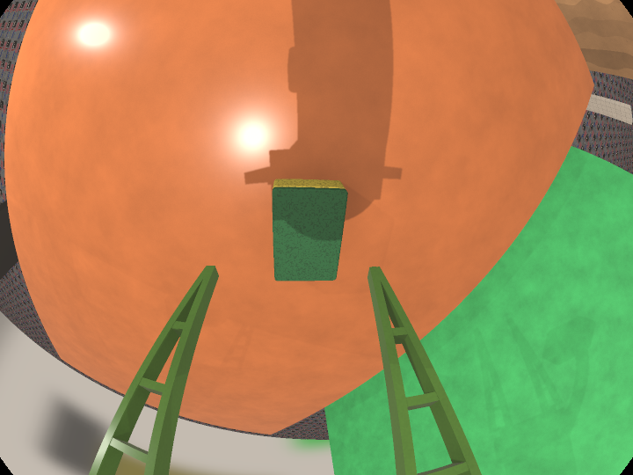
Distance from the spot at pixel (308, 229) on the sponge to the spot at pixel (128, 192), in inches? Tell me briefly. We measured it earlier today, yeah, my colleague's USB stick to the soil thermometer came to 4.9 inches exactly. approx 7 inches
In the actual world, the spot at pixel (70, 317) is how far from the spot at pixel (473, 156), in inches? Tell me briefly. 25.9 inches
